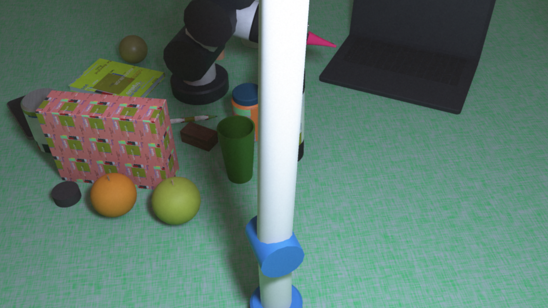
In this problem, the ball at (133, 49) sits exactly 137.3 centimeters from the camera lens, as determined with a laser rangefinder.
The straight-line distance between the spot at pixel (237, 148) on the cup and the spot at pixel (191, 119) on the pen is 25.7 centimeters.
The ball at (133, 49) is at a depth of 137.3 centimeters.
